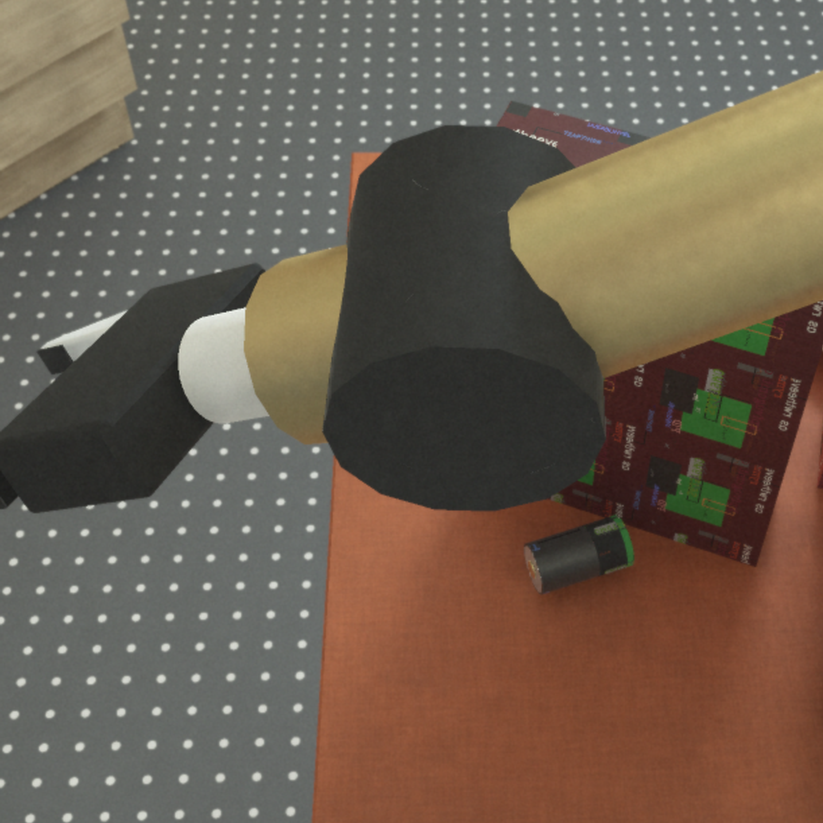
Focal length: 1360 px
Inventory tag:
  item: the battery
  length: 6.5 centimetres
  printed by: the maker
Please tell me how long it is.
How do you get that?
True span ≈ 6.5 cm, as given
Answer: 6.5 cm
